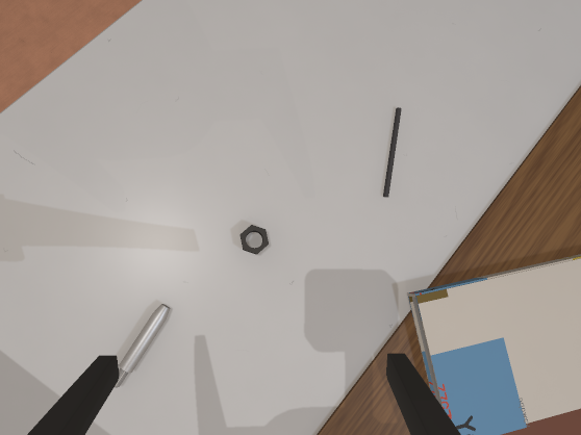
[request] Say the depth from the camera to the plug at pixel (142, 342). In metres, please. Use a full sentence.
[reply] The distance between the lens and the plug at pixel (142, 342) is 0.221 m.
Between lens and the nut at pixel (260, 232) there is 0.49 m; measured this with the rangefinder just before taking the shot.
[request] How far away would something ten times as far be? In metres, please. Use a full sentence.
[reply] That comes to 4.9 m.
